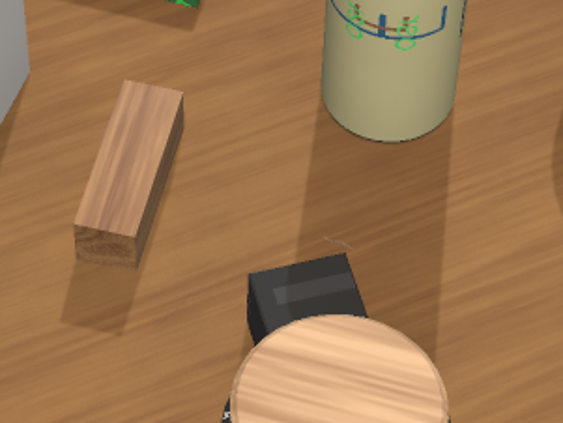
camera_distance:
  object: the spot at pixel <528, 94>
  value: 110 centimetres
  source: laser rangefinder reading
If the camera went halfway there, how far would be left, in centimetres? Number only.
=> 55
